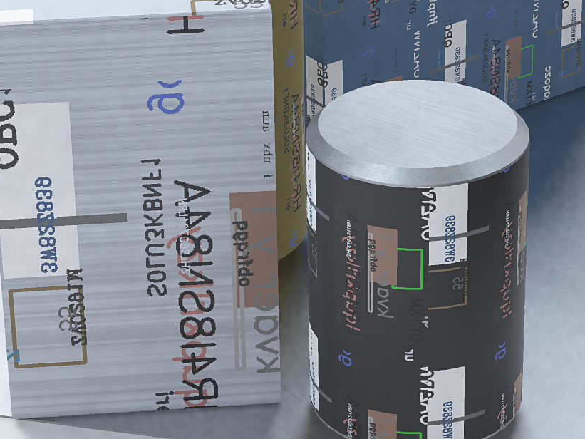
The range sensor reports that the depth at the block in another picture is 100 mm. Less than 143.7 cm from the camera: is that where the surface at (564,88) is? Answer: Yes
